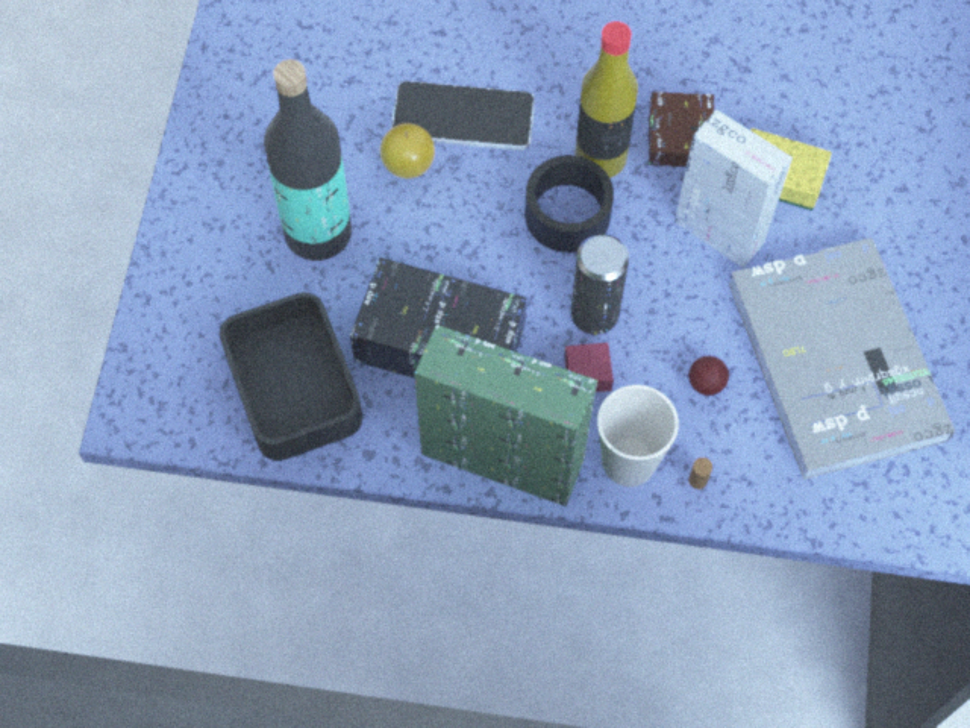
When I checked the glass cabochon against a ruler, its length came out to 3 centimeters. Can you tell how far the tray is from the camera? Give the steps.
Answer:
Physical size ≈ 16.3 cm
Edges: (266, 304), (317, 447)
Apparent size = √((317 - 266)² + (447 - 304)²) = 152 px
Focal length ≈ 1630 px
Depth = focal length · physical size / apparent size = 1630 · 16.3 / 152 = 174.8 cm
